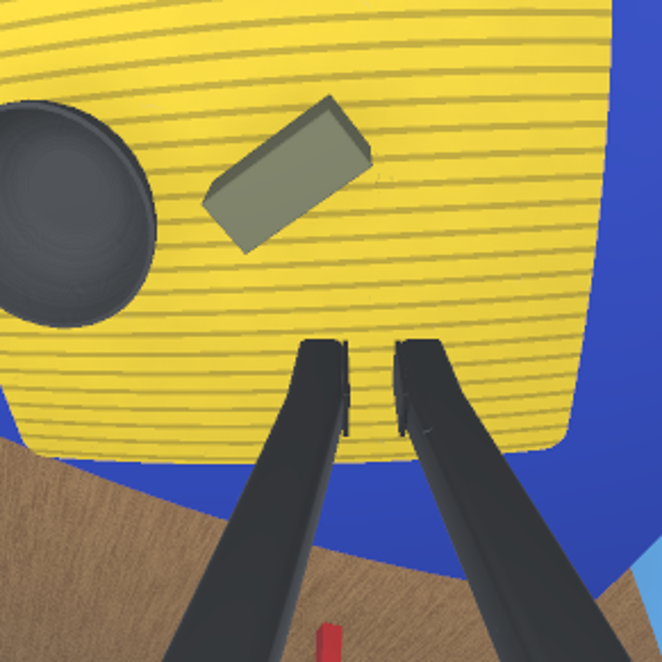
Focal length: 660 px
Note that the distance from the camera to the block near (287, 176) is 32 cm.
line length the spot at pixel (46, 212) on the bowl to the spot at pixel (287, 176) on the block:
16 cm
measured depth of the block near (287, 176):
32 cm
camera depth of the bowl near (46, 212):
37 cm
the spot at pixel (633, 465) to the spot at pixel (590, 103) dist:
29 cm
